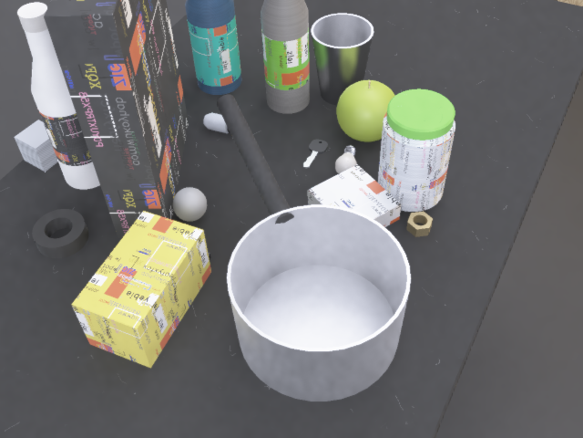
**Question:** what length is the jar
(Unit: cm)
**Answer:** 14.1

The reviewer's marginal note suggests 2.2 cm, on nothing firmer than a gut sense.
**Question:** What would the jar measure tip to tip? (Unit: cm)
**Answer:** 14.1

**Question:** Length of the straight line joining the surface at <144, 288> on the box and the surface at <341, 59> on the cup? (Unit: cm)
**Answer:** 40.6

